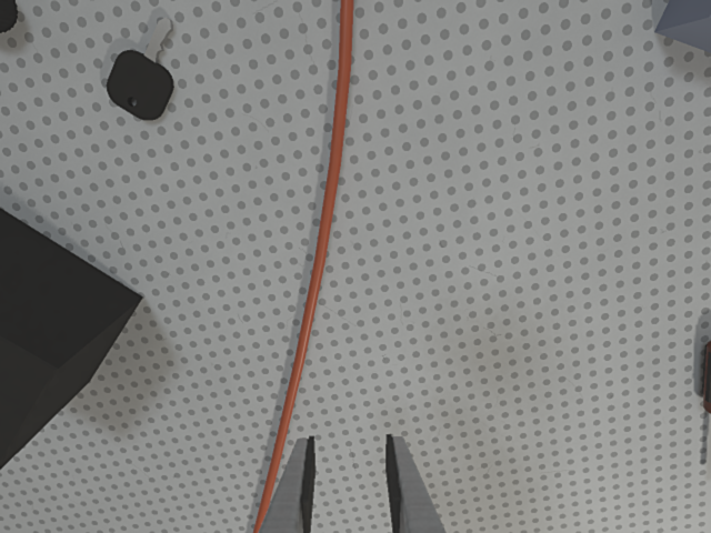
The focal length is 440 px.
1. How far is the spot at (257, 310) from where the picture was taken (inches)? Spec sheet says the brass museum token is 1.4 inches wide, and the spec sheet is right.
9.2 inches
